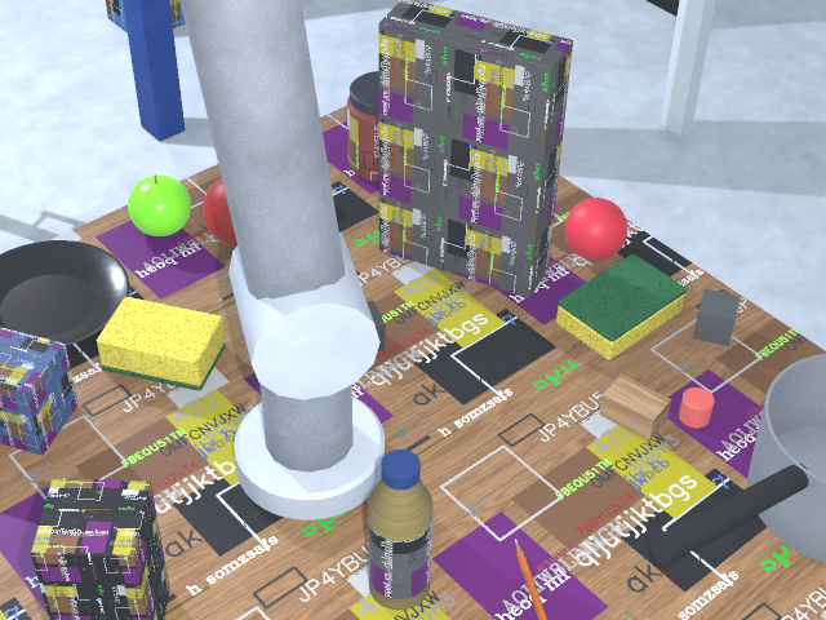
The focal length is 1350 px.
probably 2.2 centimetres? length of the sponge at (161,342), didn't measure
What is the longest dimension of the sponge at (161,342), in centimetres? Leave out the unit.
11.4
